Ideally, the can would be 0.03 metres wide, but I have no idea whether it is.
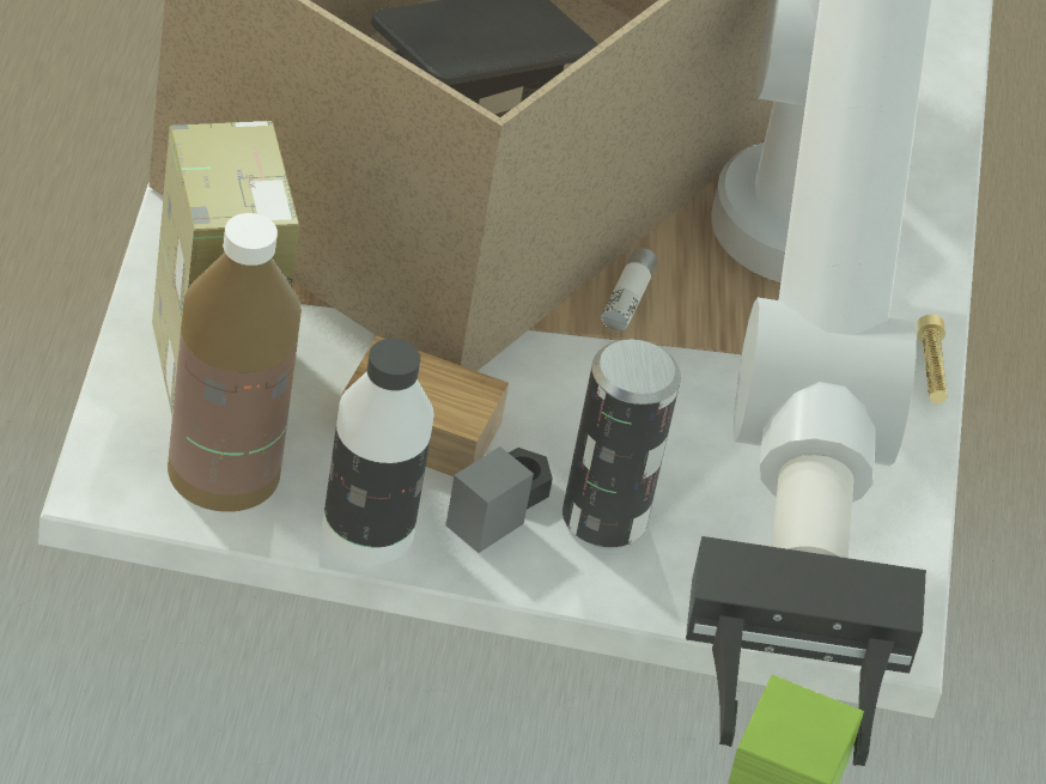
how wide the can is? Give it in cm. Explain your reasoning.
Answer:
Depth ~ 221.7 cm
Endpoints: (577, 434), (664, 452)
Size in pixels = sqrt((664 - 577)**2 + (452 - 434)**2) = 89 px
Focal length ~ 3730 px
Actual size = depth * size in pixels / focal length = 221.7 * 89 / 3730 = 5.3 cm
